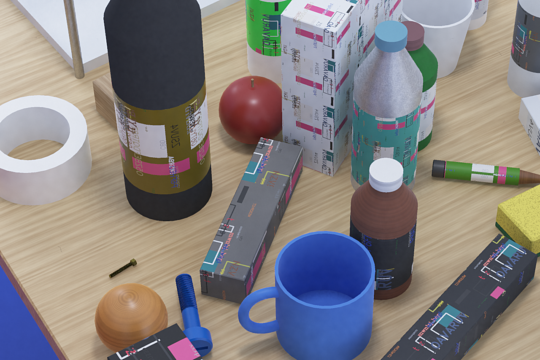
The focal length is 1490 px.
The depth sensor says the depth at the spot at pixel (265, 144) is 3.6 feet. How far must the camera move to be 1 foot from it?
That would be 2.6 feet.
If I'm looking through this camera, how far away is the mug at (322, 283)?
Depth: 3.4 feet.
